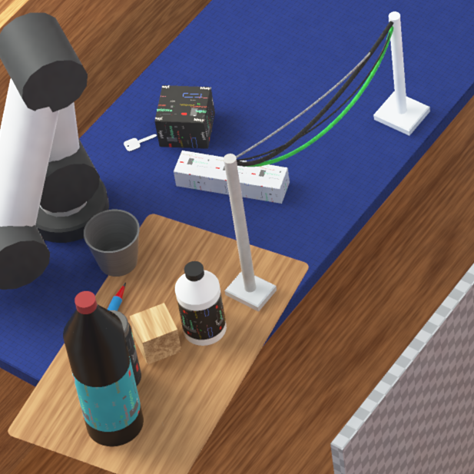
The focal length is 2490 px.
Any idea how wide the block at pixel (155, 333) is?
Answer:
Edge to edge, the block at pixel (155, 333) spans 0.06 meters.
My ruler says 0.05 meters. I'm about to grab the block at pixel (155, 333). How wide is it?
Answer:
The true width of the block at pixel (155, 333) is 0.05 meters.
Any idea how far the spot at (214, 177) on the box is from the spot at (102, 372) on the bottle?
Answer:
As the crow flies, the spot at (214, 177) on the box to the spot at (102, 372) on the bottle is 0.41 meters.
